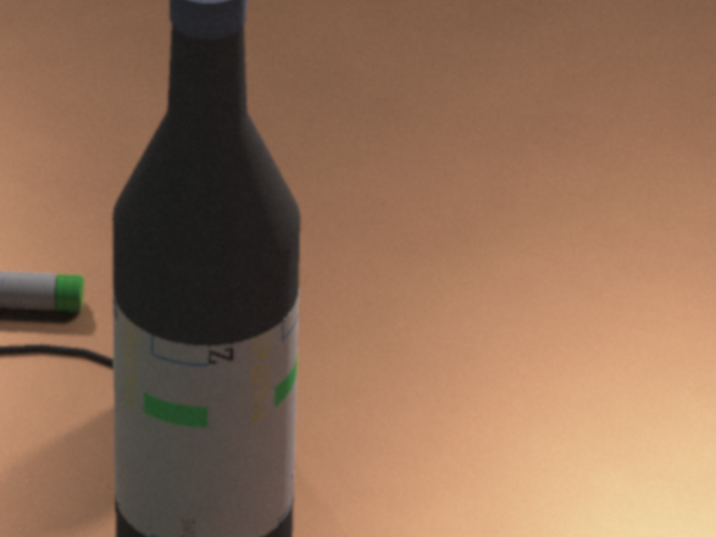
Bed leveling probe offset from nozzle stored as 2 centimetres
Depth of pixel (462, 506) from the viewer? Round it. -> 190 centimetres
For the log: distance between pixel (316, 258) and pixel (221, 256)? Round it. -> 32 centimetres
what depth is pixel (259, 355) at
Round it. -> 176 centimetres
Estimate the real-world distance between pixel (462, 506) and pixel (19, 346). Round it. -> 22 centimetres
